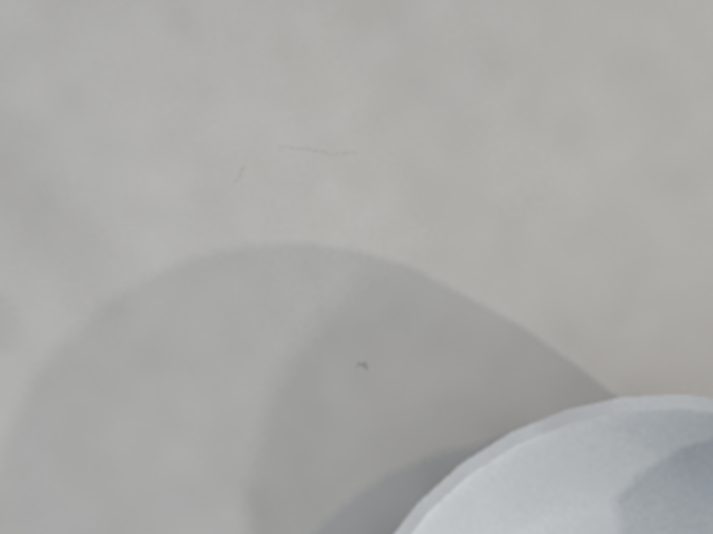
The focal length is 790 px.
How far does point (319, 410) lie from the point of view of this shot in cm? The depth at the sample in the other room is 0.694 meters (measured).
Point (319, 410) is at a depth of 20.6 cm.

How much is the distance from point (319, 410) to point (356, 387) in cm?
From point (319, 410) to point (356, 387) it is 1.1 cm.

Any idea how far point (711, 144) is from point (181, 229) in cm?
As the crow flies, point (711, 144) to point (181, 229) is 13.7 cm.

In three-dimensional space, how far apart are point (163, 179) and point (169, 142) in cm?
From point (163, 179) to point (169, 142) it is 1 cm.

